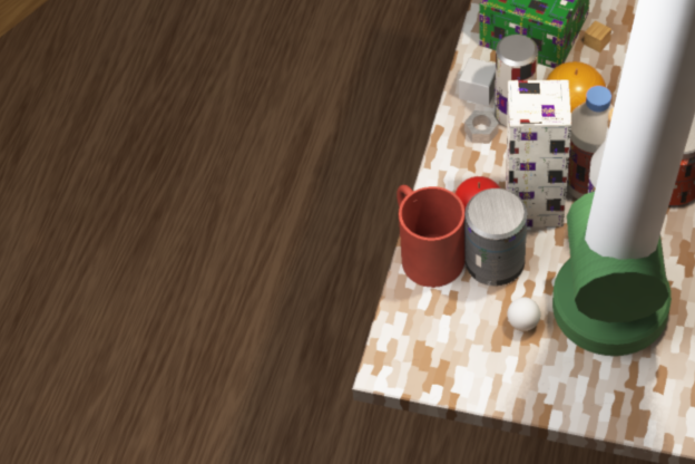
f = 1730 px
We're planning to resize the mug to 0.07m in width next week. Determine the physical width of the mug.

0.08m

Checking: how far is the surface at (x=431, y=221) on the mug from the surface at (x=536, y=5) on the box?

0.34m

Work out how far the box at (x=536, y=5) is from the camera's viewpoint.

2.29m

